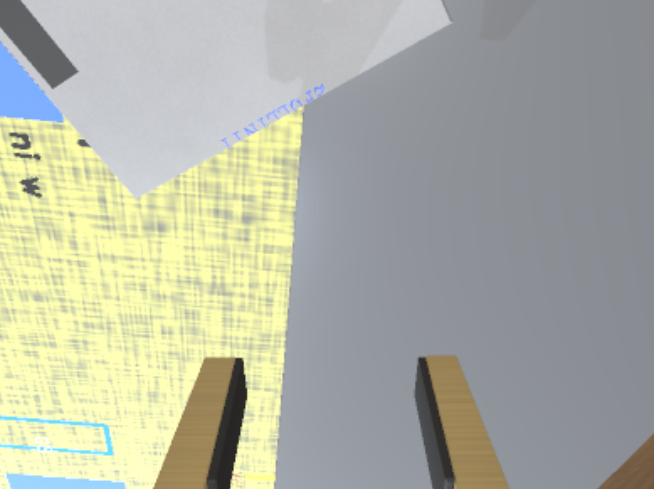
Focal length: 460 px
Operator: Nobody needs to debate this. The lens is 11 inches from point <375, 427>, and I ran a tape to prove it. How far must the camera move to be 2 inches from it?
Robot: 9 inches
